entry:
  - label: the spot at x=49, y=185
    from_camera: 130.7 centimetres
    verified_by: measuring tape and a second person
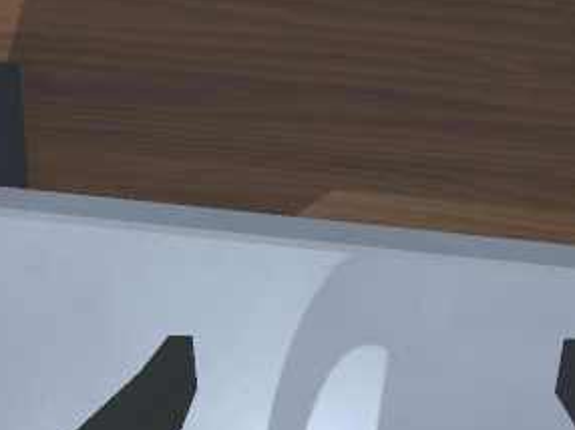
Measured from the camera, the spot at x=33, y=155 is 129.6 centimetres away.
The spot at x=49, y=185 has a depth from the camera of 130.7 centimetres.
